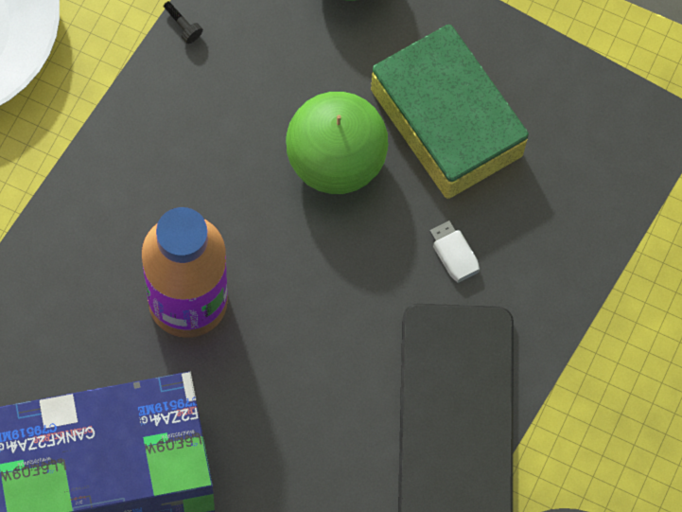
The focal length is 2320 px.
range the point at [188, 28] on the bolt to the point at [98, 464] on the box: 0.32 meters
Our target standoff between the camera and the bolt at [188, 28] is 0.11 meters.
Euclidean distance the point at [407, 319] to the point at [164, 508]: 0.2 meters
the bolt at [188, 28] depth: 1.51 meters
